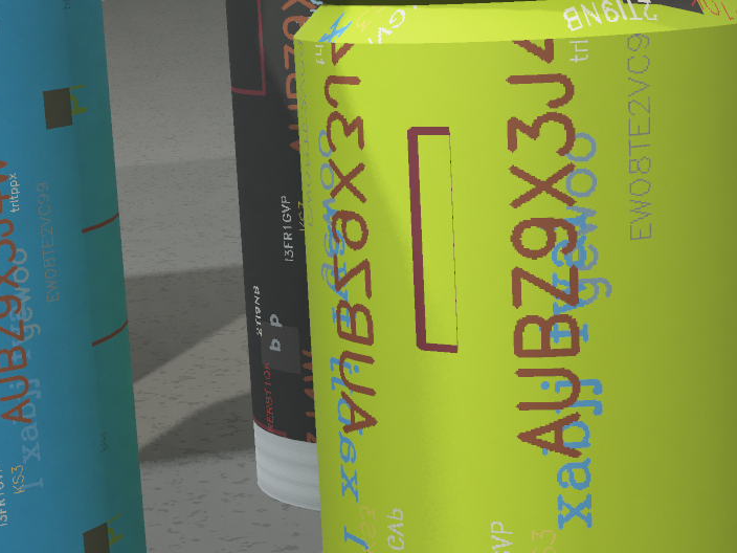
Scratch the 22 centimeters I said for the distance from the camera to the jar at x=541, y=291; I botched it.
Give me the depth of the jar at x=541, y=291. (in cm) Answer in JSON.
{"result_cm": 24.9}
